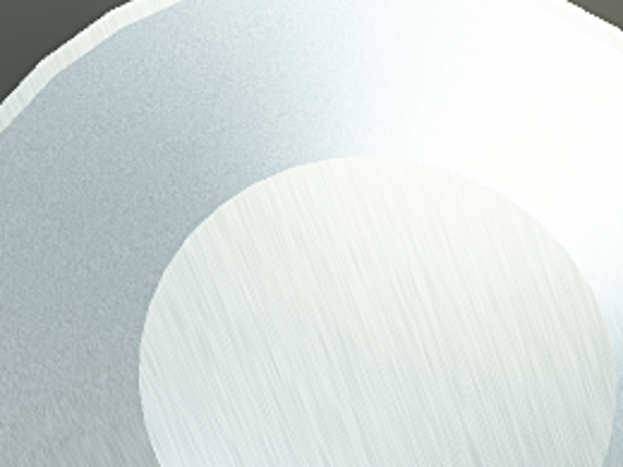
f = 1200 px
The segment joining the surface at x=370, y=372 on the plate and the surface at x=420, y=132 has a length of 48mm.
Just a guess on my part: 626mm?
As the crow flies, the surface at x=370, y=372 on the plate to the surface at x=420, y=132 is 48mm.
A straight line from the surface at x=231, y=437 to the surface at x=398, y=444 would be 33mm long.
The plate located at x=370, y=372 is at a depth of 231mm.
